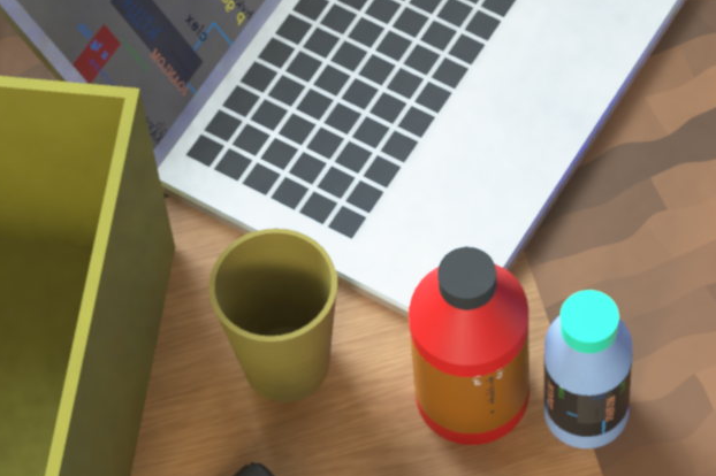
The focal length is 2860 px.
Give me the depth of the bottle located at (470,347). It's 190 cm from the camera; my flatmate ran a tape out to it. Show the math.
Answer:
Distance ≈ 190.0 cm, as given
So the depth is 190.0 cm.
